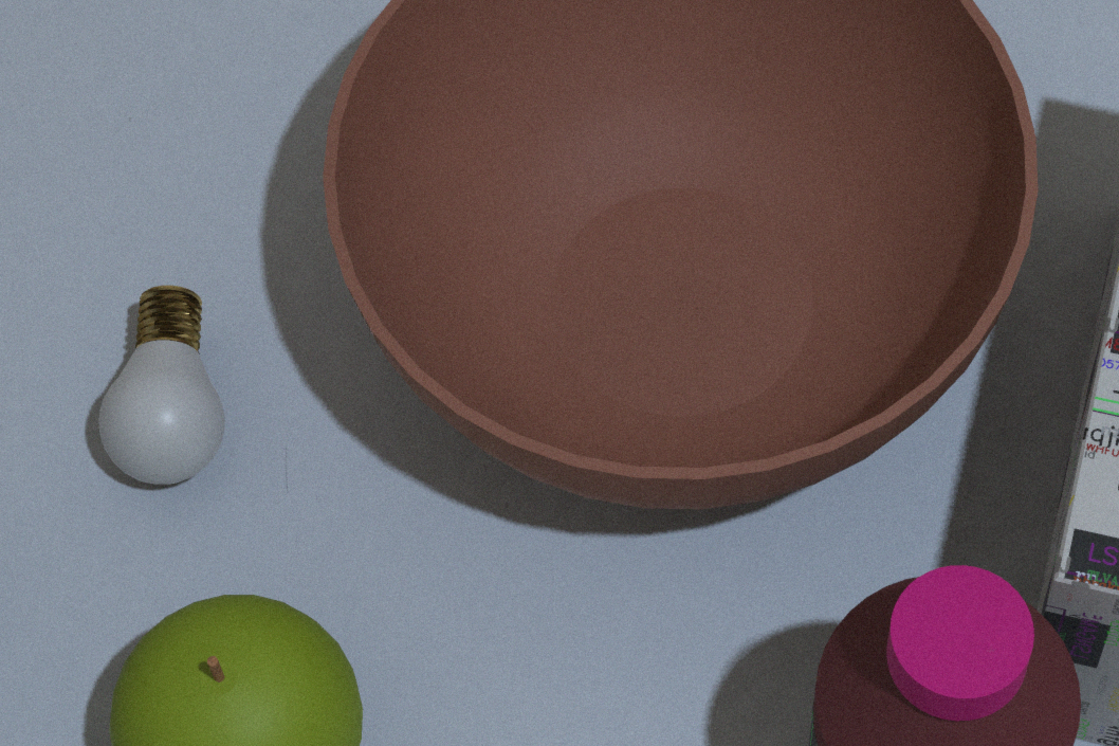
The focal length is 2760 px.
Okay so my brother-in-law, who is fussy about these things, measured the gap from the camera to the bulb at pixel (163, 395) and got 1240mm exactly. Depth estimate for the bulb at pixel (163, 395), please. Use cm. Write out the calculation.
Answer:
Distance from the camera ≈ 124.0 cm, as given
Answer: 124.0 cm
